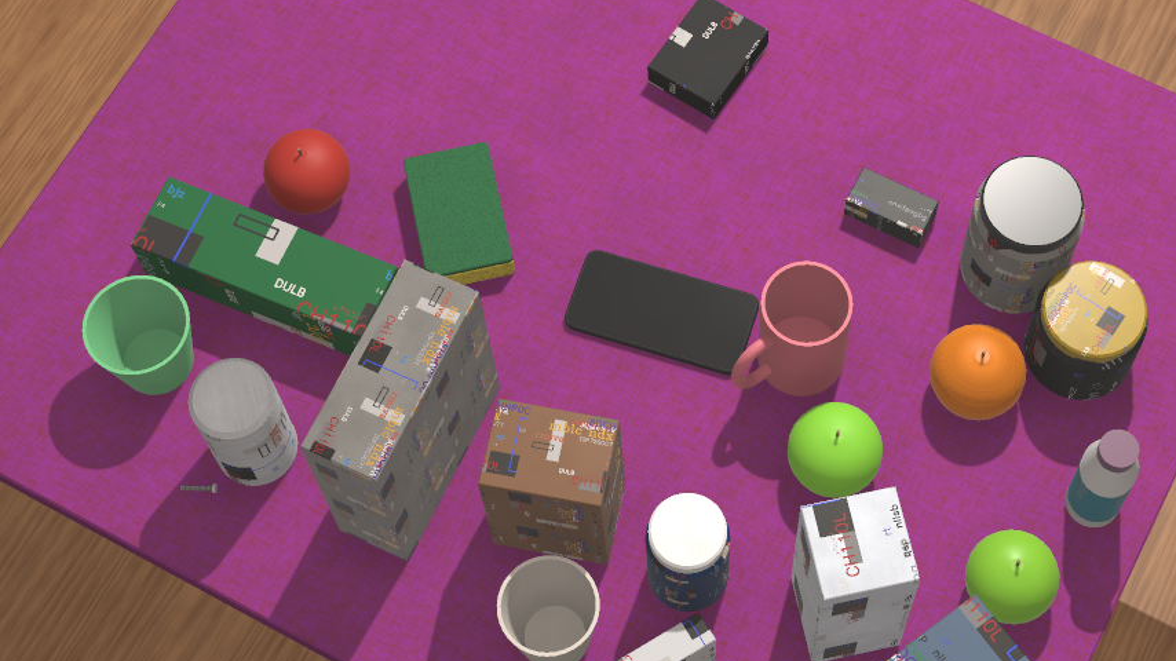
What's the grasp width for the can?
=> Close to 0.06 m.
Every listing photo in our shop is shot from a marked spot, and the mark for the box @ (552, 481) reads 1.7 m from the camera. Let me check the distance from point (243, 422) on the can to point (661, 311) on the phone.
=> It comes to 0.36 m.
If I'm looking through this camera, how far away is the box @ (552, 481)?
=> I'll go with the given 1.7 m.
